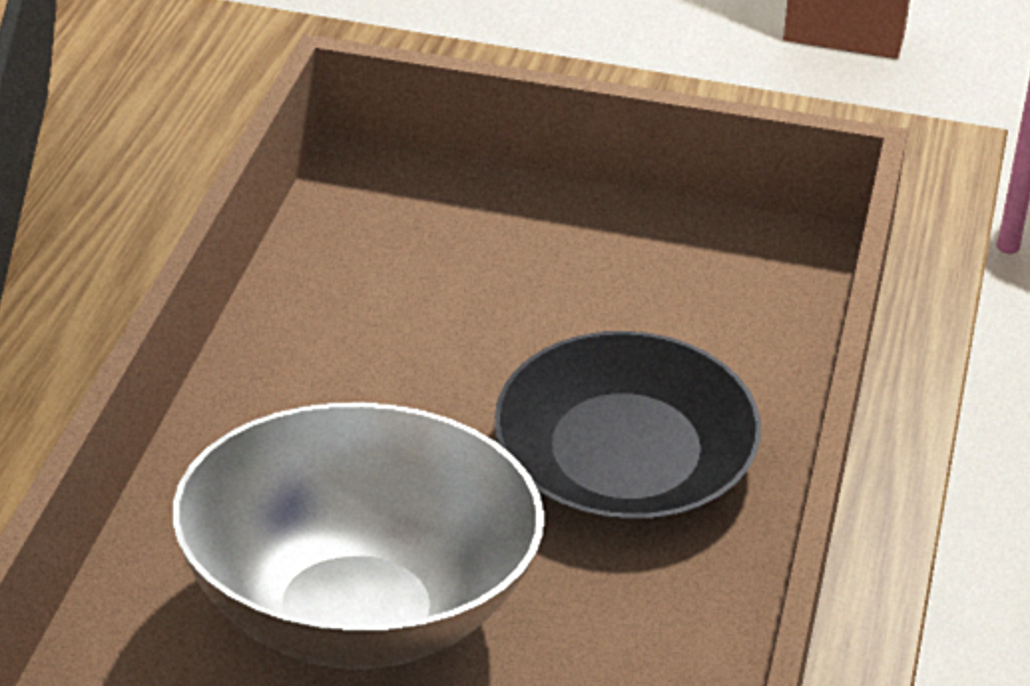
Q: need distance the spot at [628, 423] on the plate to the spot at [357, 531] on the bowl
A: 17.7 centimeters
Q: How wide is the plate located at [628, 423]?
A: 14.8 centimeters
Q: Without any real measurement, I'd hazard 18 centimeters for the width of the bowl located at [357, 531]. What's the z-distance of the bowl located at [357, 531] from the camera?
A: 116.9 centimeters
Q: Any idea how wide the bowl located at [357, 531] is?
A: 18.3 centimeters
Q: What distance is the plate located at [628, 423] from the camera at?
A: 124.6 centimeters
